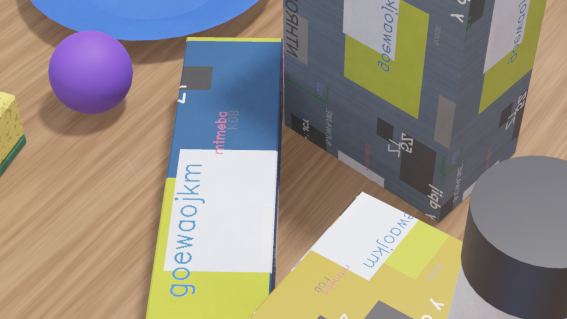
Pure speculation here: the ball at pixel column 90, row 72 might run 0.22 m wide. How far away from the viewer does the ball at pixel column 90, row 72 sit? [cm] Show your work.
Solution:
Actual size ≈ 4.3 cm
Endpoints: (60, 42), (120, 102)
Size in the image = sqrt((120 - 60)^2 + (102 - 42)^2) = 85 px
Focal length ≈ 1060 px
Depth = focal length * actual size / size in the image = 1060 * 4.3 / 85 = 53.6 cm
